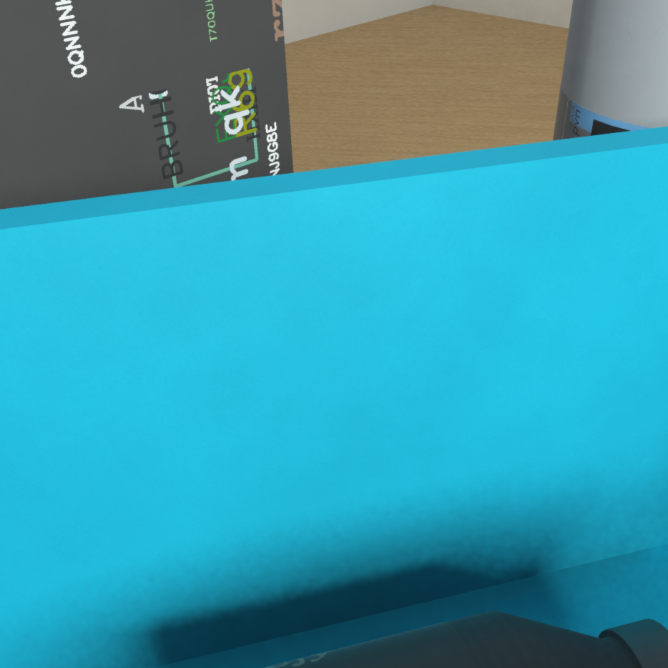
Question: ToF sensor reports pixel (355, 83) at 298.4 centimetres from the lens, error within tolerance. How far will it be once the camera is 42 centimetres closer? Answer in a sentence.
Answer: That comes to 256.4 centimetres.

